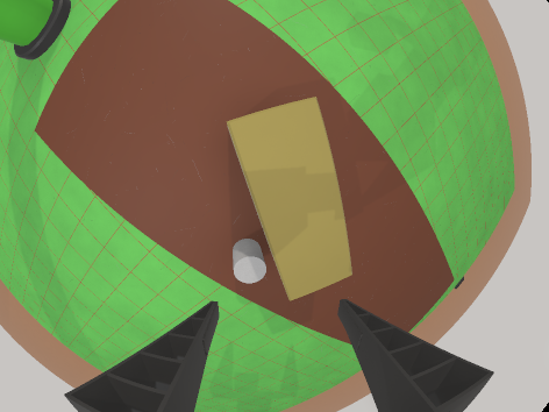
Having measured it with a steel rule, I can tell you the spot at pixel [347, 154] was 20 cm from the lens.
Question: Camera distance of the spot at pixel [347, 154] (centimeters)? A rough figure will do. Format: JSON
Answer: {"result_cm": 20}

